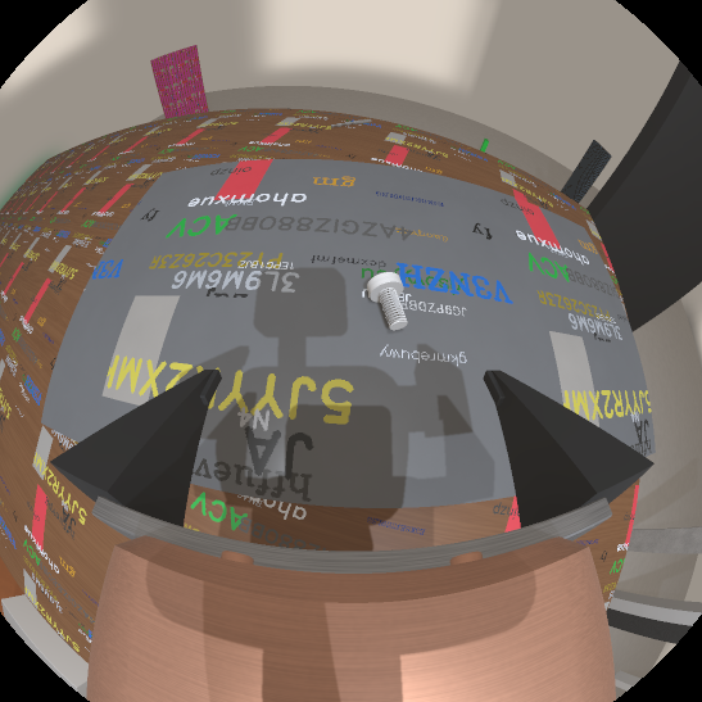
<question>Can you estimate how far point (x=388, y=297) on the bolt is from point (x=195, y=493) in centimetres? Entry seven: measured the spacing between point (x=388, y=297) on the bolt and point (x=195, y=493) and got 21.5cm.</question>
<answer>It comes to 21.5cm.</answer>
